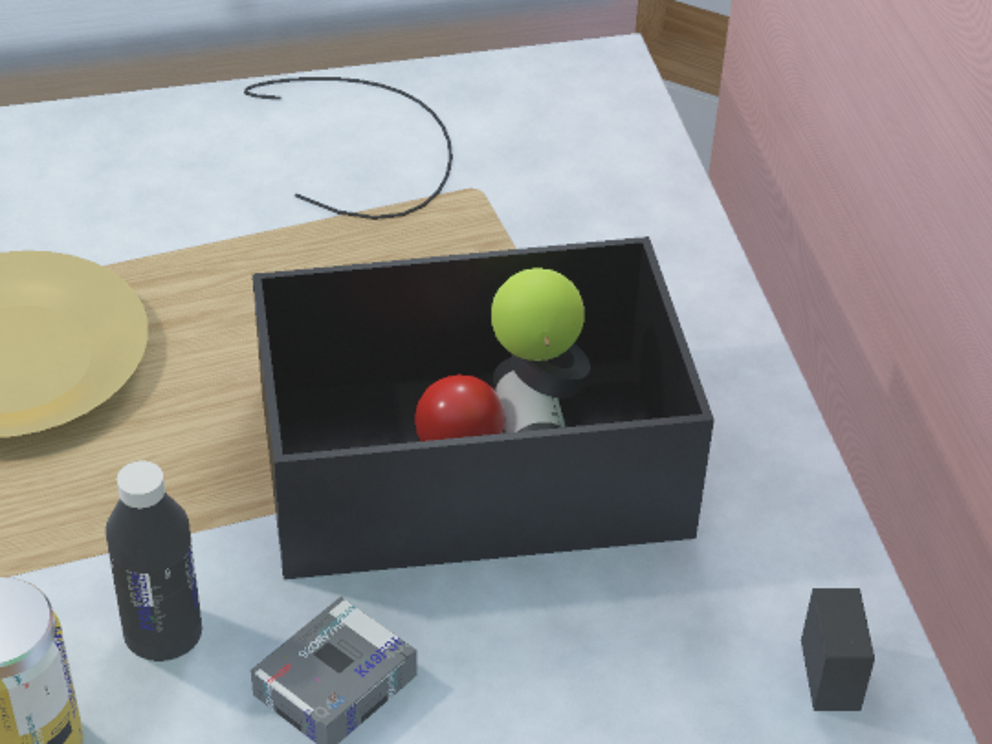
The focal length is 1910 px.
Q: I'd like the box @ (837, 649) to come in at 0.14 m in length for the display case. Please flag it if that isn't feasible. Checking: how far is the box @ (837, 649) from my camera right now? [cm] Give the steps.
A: Real span ≈ 8.0 cm
Endpoints: (837, 589), (837, 710)
Apparent span = 710 − 589 = 121 px
Depth = focal length × real span ÷ apparent span = 1910 × 8.0 ÷ 121 = 126.3 cm
